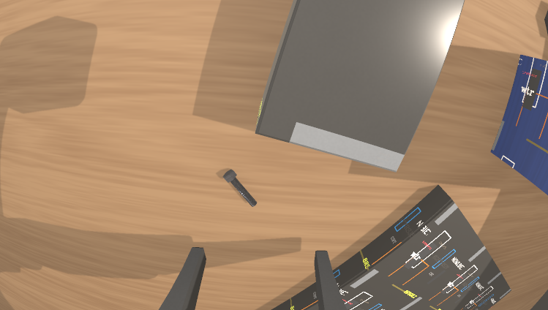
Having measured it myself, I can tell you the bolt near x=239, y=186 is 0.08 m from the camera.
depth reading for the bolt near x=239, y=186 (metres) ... 0.08
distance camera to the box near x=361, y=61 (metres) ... 0.047
